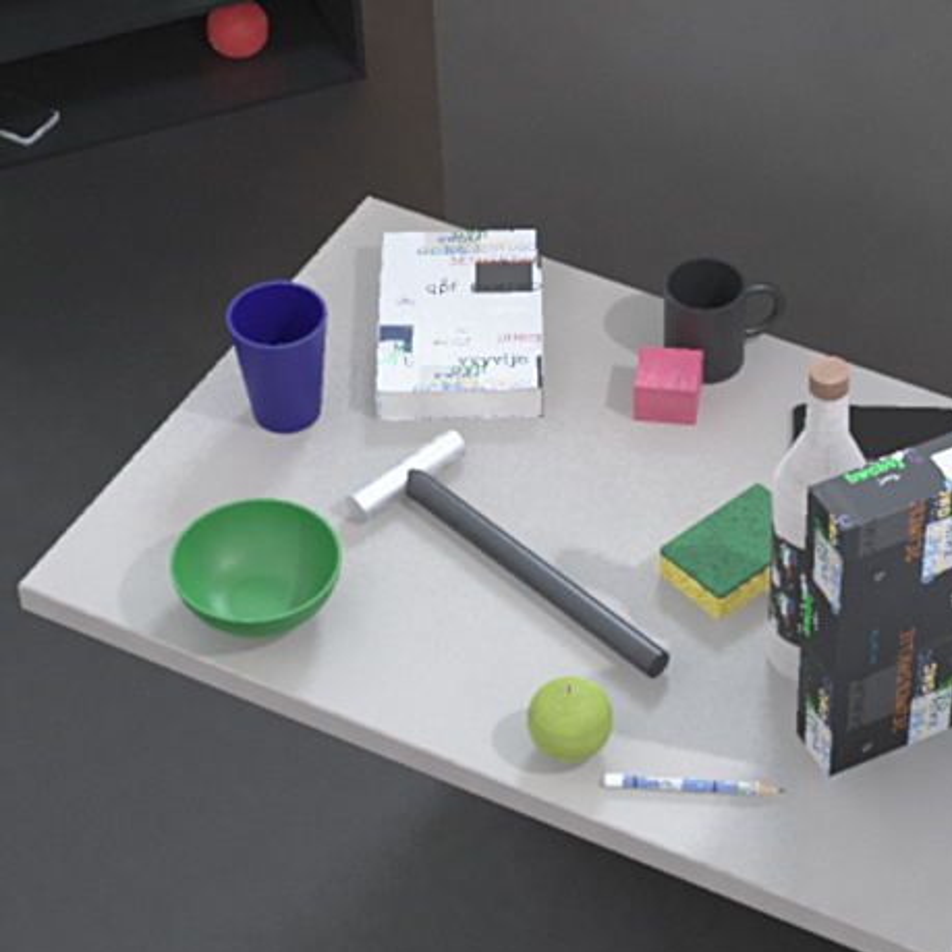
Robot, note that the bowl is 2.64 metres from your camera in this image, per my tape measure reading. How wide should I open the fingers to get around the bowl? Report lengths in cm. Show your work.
Distance from the camera = 264.0 cm (given)
Edges: (171, 567), (339, 567)
Size in pixels = 339 - 171 = 168 px
Focal length ≈ 3310 px
Physical size = distance from the camera * size in pixels / focal length = 264.0 * 168 / 3310 = 13.4 cm
